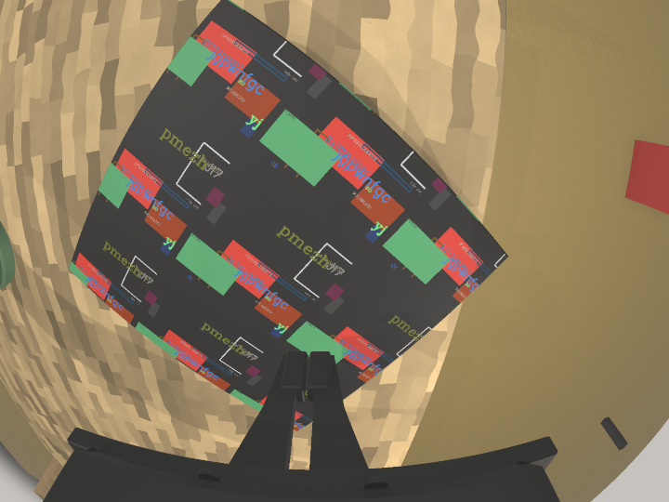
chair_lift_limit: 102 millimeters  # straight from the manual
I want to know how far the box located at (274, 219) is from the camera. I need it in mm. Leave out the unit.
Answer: 154
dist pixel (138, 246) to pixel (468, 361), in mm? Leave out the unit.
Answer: 1431
